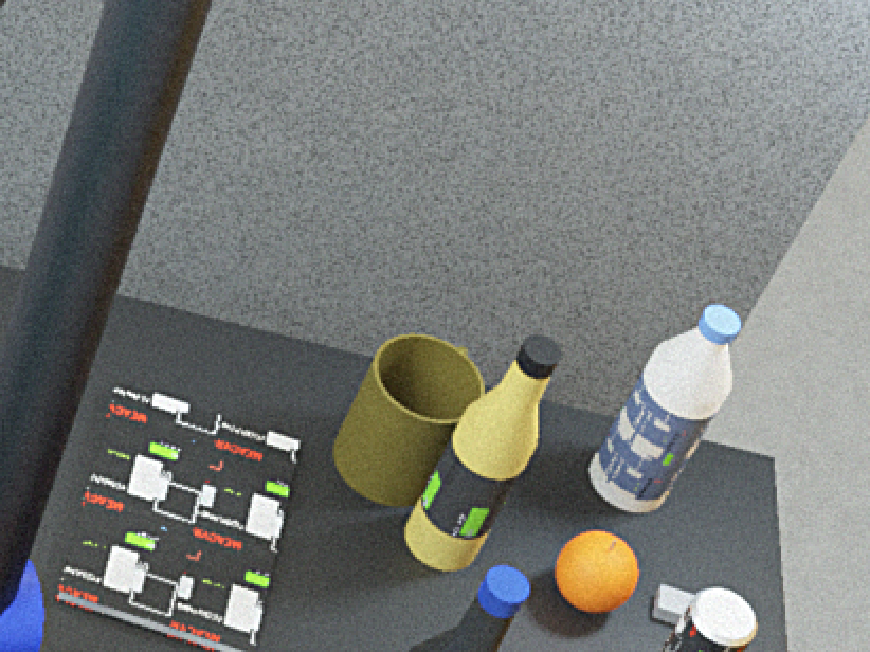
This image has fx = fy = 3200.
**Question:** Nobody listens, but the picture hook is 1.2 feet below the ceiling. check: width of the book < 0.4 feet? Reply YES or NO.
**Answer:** NO

